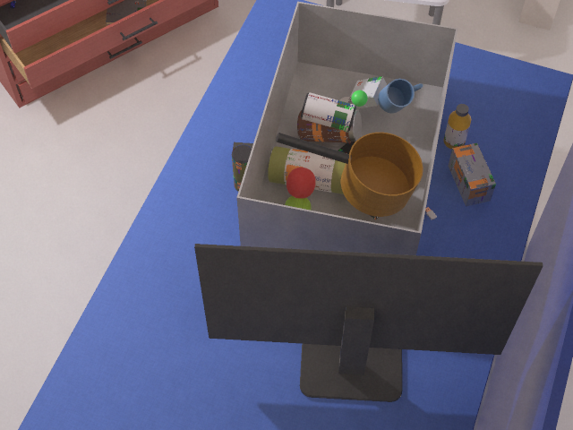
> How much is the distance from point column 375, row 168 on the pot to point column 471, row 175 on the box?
0.23 m.
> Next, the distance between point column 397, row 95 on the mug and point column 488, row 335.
0.71 m.
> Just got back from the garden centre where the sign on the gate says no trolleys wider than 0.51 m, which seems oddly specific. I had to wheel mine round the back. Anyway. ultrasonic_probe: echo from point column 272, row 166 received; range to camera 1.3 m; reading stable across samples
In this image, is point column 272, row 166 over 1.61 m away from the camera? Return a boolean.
False
